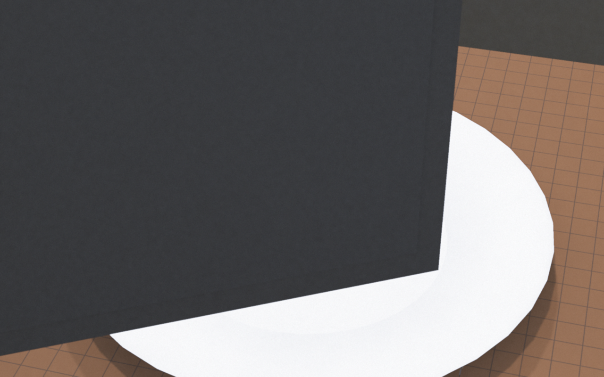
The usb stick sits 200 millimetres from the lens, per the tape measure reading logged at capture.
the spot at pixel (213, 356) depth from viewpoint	555 millimetres.
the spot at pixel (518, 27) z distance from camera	1053 millimetres.
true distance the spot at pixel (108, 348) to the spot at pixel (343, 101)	271 millimetres.
